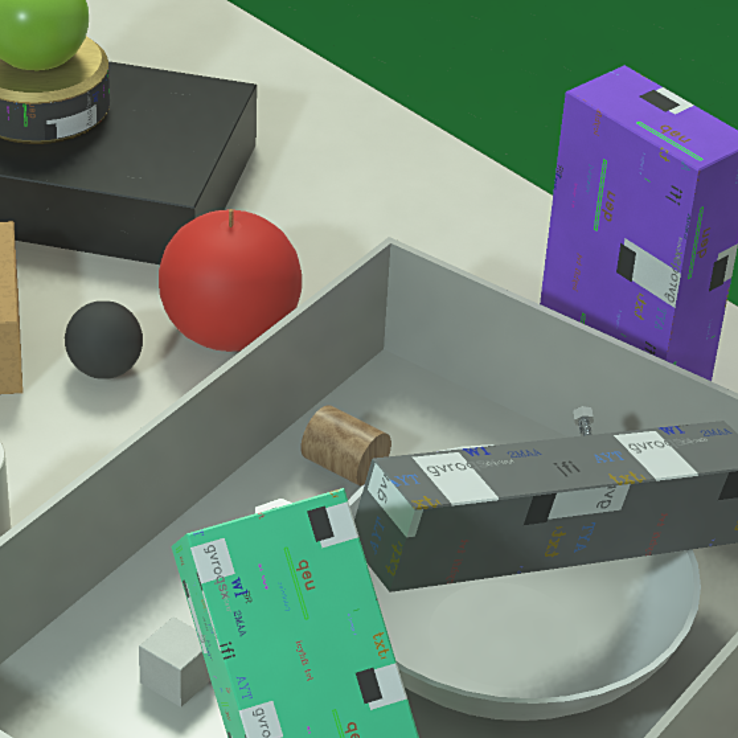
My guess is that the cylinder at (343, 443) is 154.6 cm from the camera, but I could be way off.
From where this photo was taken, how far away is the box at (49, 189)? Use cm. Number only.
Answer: 130.9
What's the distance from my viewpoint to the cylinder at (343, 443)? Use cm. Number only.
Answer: 116.4
